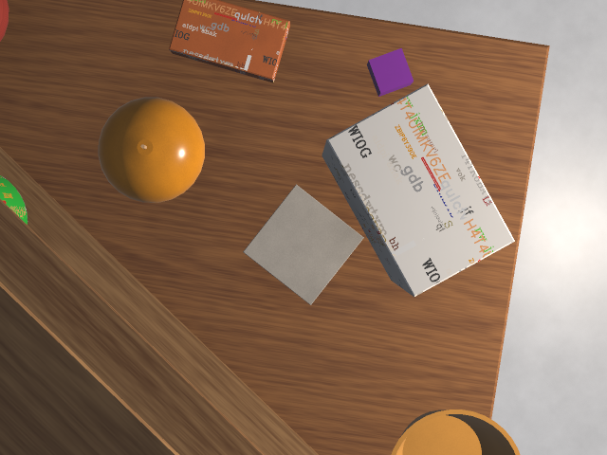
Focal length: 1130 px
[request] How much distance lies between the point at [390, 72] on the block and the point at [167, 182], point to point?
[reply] My estimate is 17.3 cm.
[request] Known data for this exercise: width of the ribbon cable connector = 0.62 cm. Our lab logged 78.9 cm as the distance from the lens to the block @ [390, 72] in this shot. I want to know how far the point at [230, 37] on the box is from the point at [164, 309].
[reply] 19.8 cm
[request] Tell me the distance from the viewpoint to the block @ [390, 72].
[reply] The camera is 78.9 cm from the block @ [390, 72].
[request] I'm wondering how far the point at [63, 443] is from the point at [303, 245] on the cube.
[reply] It comes to 28.9 cm.
